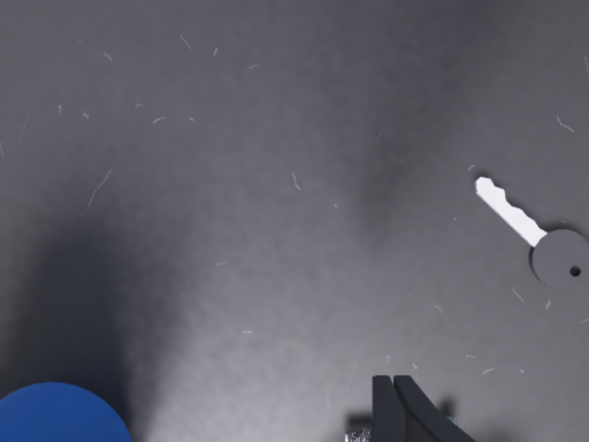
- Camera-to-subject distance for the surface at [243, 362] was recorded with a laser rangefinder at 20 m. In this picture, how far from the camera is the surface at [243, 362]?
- About 20 cm, going by the photo. Is 20 m a typo?
